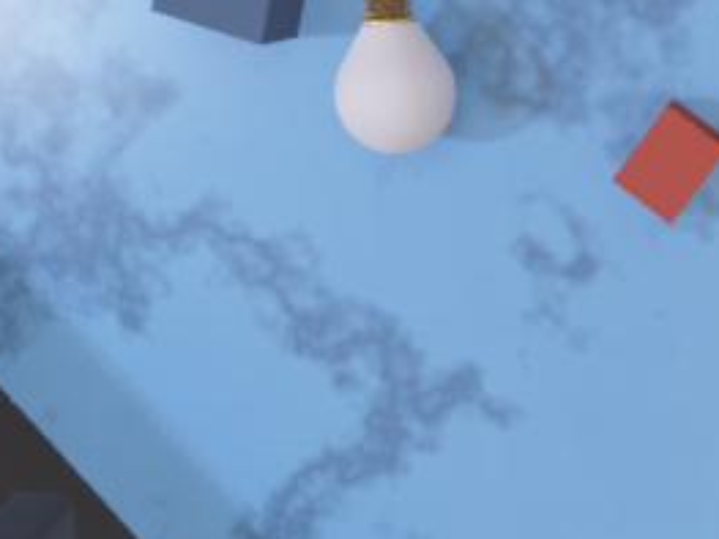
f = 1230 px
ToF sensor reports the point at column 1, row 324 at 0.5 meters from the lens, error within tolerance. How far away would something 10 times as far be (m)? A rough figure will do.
Going by the figure you gave, it's 5 meters.
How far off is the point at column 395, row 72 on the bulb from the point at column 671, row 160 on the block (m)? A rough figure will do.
It comes to 0.09 meters.
